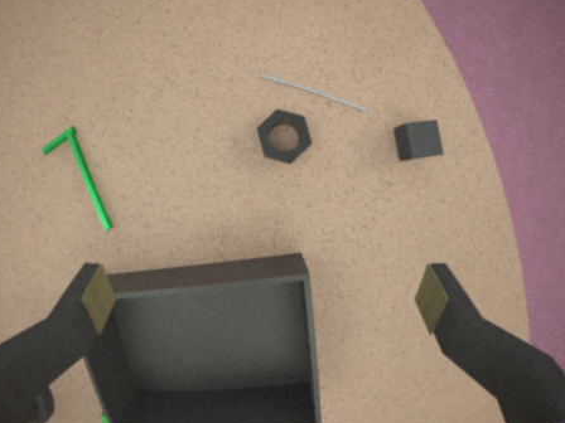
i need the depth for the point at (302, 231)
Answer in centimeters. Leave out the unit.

23.3

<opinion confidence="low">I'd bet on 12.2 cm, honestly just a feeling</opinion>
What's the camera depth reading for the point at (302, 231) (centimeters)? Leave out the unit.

23.3

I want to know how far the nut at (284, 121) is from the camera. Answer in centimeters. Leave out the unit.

21.4

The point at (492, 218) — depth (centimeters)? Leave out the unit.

23.6

